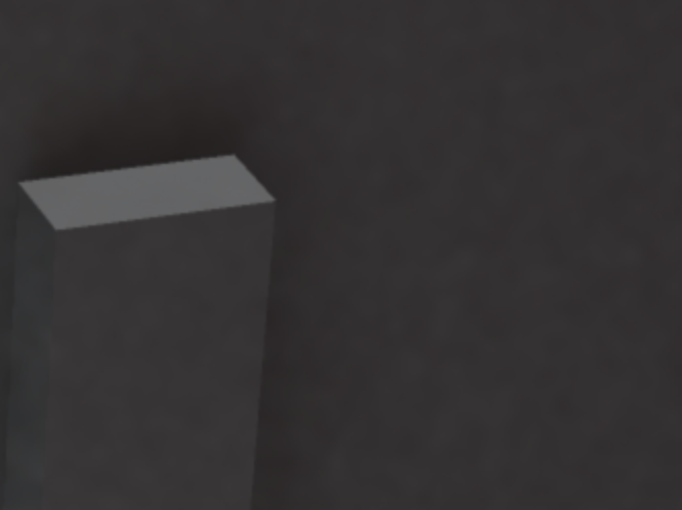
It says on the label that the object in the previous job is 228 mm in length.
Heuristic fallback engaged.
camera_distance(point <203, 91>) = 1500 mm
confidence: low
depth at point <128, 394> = 905 mm.
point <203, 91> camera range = 907 mm.
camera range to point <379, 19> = 919 mm.
